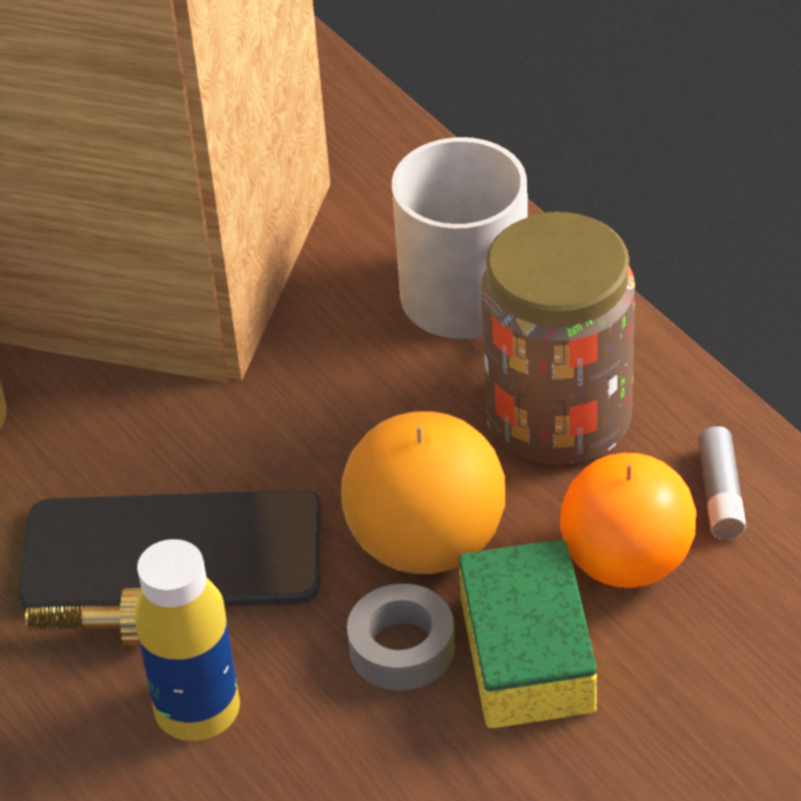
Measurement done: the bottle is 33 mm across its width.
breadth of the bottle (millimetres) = 33
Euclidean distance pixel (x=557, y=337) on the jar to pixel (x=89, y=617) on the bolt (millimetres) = 219
